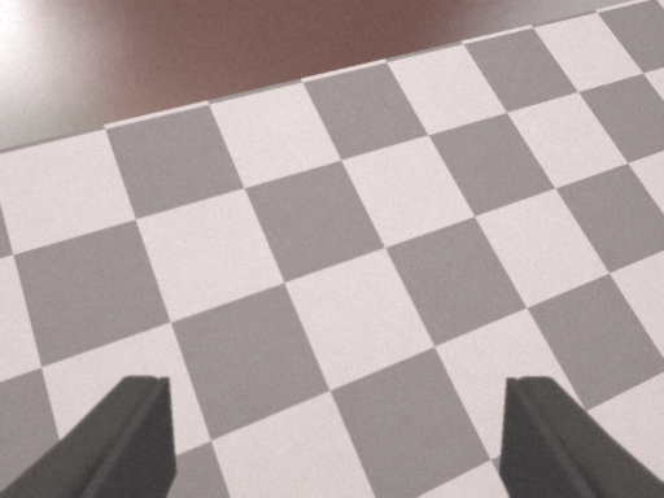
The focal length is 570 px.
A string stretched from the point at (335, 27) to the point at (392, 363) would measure 138 mm.
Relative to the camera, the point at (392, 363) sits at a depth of 175 mm.
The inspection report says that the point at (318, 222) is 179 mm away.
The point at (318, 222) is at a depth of 179 mm.
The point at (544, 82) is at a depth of 220 mm.
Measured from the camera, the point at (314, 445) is 151 mm away.
